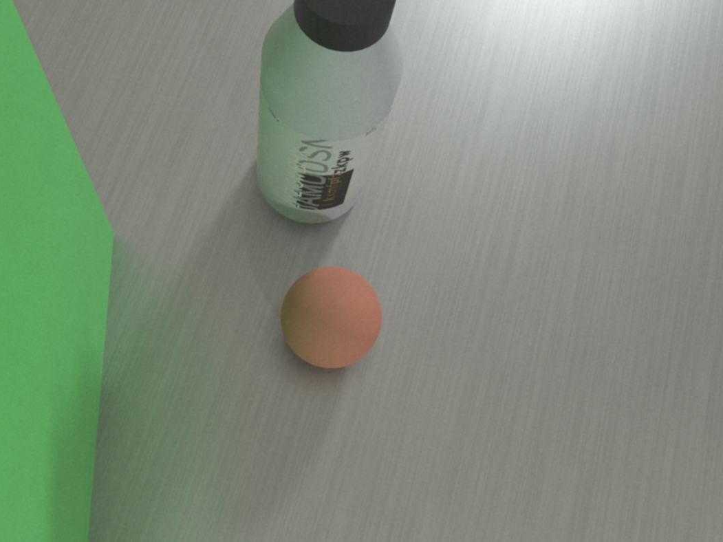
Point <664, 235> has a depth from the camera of 357 mm.
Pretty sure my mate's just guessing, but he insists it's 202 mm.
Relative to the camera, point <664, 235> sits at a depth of 357 mm.
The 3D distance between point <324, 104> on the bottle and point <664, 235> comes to 192 mm.
